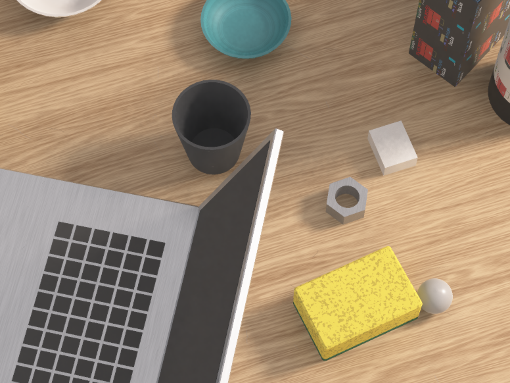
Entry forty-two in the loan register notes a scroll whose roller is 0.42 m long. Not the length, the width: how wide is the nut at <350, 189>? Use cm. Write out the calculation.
Distance ≈ 132.4 cm
Opposite edges: (327, 198), (365, 203)
Size in pixels = √((365 − 327)² + (203 − 198)²) = 38 px
Focal length ≈ 1330 px
Real size = distance × size in pixels ÷ focal length = 132.4 × 38 ÷ 1330 = 3.8 cm
